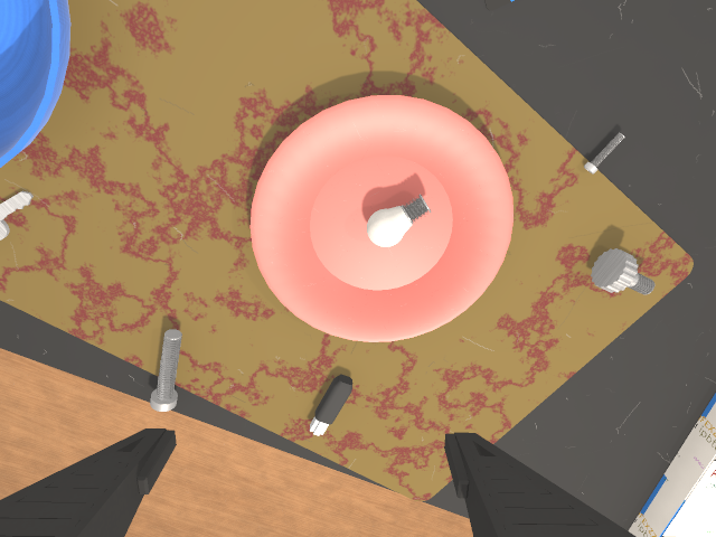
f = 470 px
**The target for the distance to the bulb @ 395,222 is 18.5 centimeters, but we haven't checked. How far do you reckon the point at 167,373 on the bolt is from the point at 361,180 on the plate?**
Approximately 19.5 centimeters

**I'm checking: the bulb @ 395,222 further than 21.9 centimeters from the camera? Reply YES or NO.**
YES

